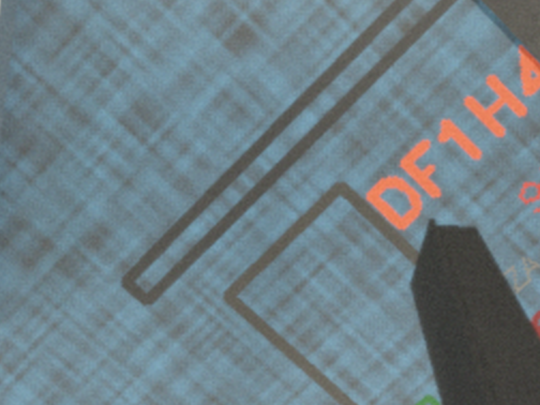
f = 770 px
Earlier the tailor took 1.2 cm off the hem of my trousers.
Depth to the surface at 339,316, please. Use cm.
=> 20.4 cm
